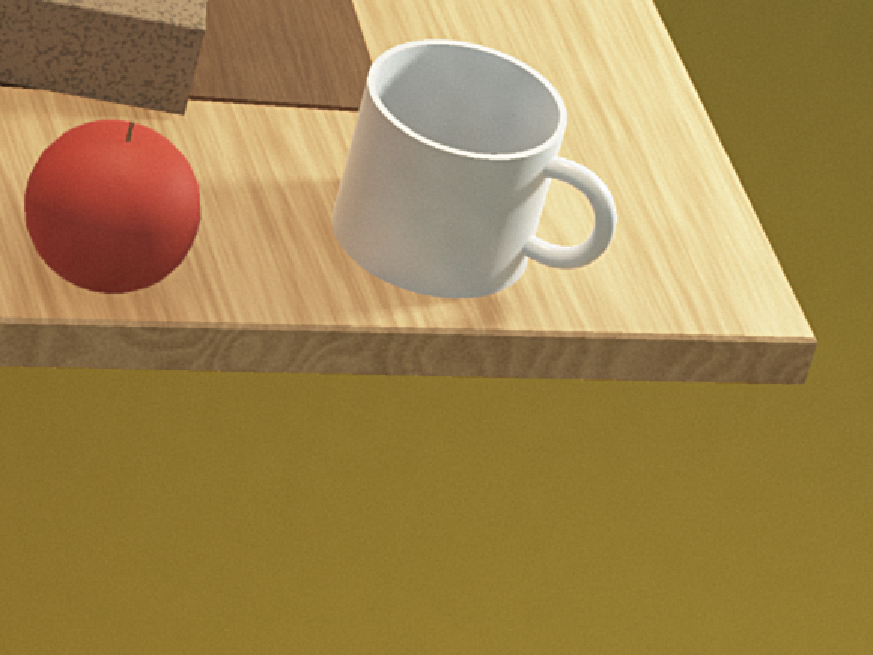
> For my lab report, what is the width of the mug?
approximately 0.12 m
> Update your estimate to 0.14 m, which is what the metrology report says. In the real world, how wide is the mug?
0.14 m
